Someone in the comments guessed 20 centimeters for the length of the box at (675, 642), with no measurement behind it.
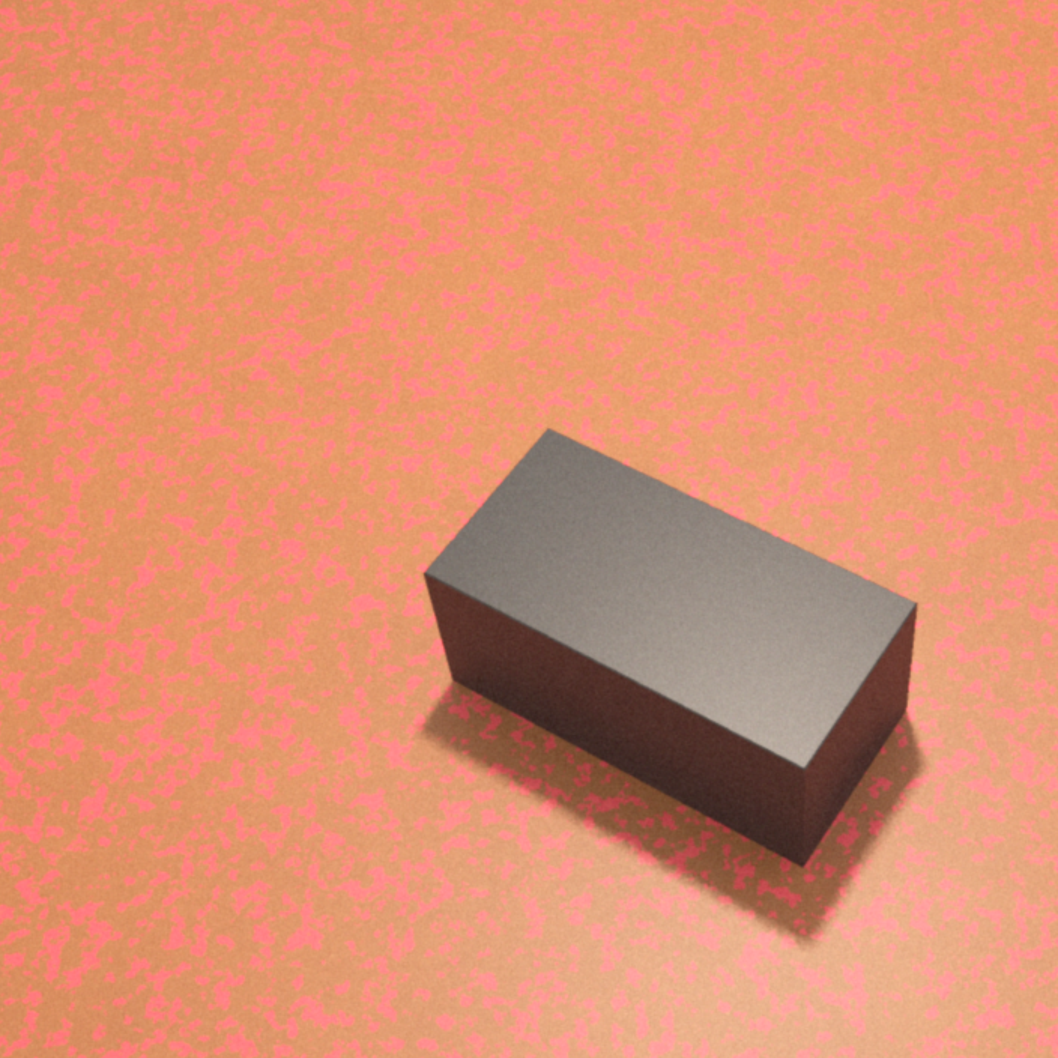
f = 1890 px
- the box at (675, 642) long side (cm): 22.8
